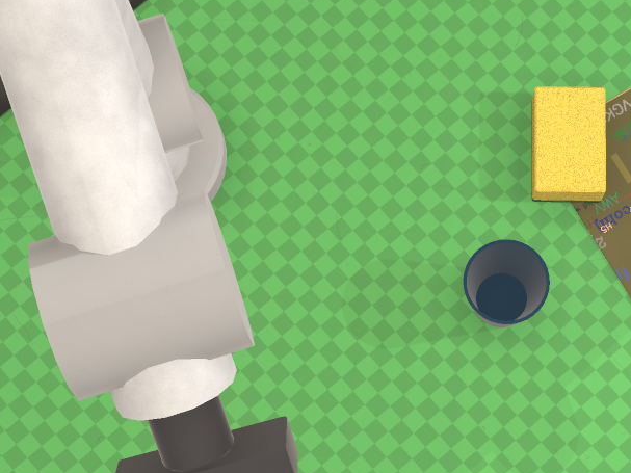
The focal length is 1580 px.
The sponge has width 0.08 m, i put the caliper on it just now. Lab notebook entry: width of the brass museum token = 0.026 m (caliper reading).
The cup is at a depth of 1.73 m.
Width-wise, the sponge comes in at 0.08 m.
